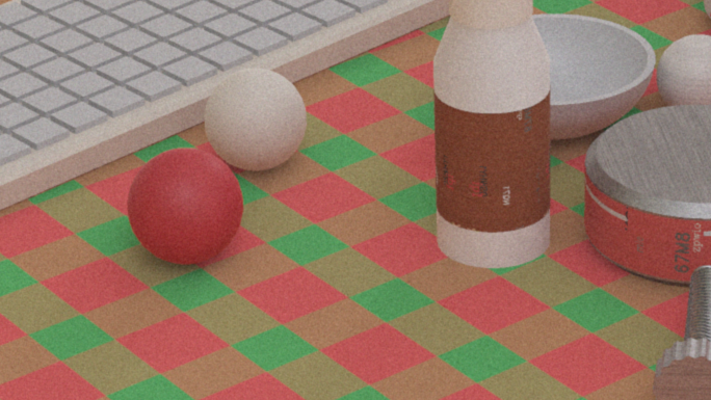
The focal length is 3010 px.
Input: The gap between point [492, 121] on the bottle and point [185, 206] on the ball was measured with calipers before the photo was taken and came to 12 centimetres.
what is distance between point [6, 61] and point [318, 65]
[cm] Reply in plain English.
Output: From point [6, 61] to point [318, 65] it is 13.4 centimetres.
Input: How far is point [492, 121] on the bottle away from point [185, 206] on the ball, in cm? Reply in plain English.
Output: A string stretched from point [492, 121] on the bottle to point [185, 206] on the ball would measure 12 centimetres.
